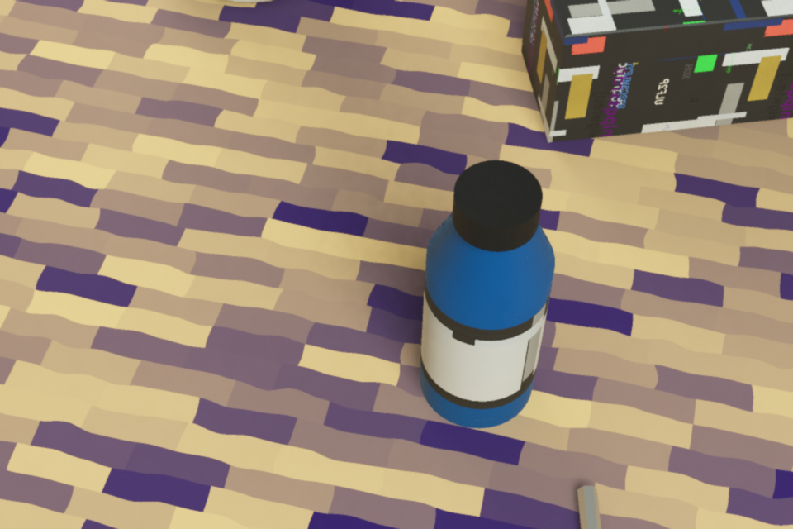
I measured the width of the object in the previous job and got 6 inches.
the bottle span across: 1.7 inches.
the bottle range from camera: 17.4 inches.
